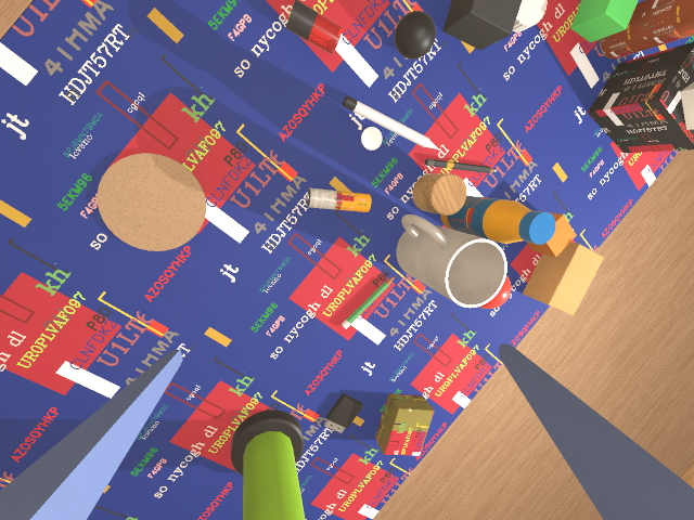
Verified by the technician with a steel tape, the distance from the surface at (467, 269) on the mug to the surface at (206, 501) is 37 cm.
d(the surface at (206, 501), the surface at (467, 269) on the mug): 37 cm.
